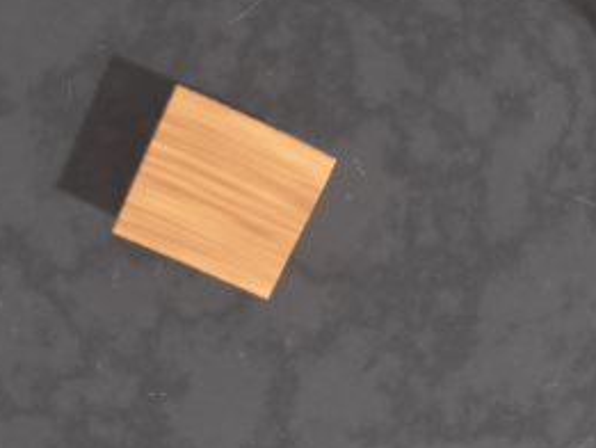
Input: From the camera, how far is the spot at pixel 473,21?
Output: about 26.1 cm
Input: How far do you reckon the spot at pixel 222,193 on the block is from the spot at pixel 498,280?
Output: about 15.3 cm
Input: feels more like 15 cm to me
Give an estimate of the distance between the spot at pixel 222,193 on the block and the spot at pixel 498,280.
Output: about 15.3 cm
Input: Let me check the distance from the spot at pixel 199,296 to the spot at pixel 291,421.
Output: about 8.1 cm
